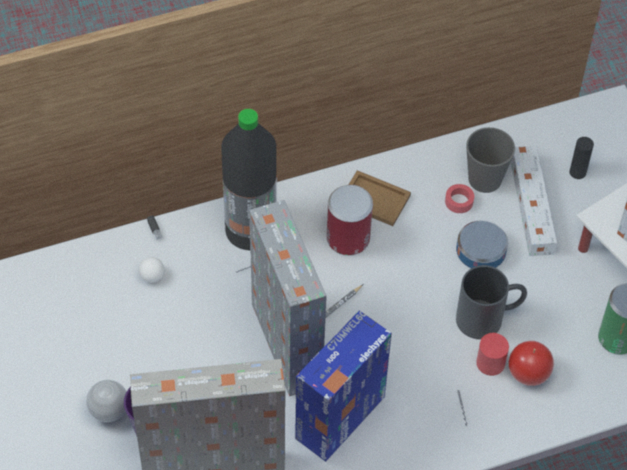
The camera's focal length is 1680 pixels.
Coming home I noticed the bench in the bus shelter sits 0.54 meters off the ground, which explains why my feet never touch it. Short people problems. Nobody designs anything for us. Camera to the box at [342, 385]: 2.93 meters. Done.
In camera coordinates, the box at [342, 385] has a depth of 2.93 meters.
